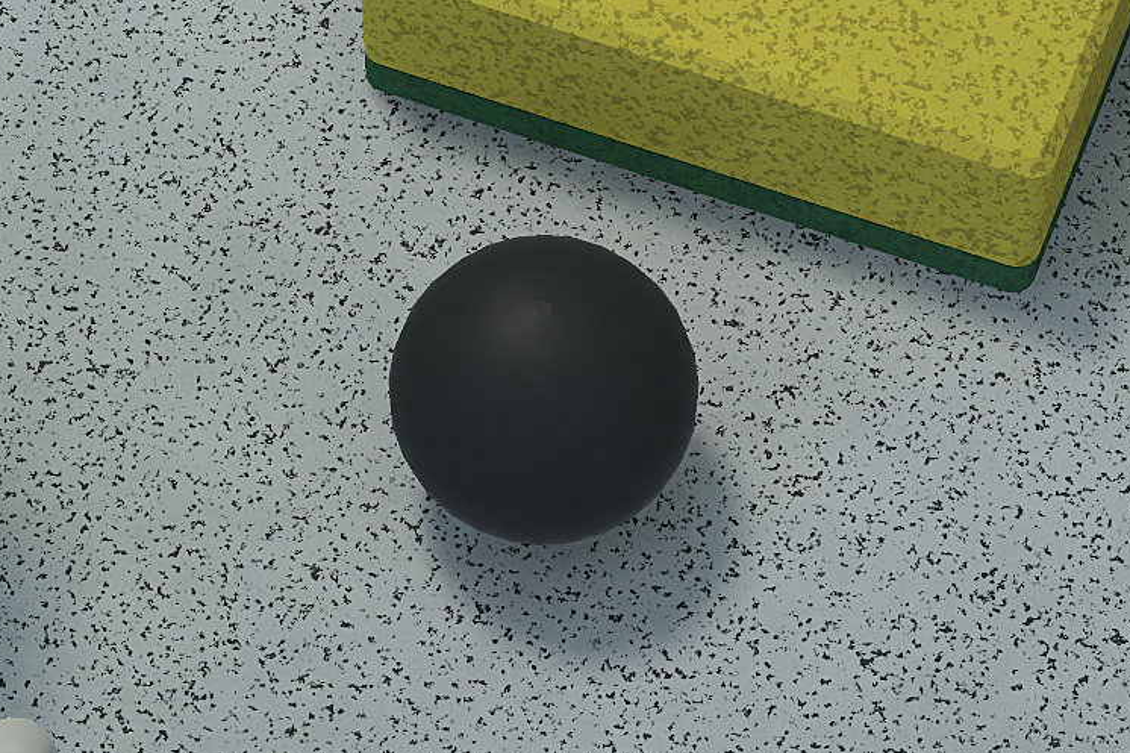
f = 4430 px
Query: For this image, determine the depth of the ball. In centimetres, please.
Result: 59.1cm
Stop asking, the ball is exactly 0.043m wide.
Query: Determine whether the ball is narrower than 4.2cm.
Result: No
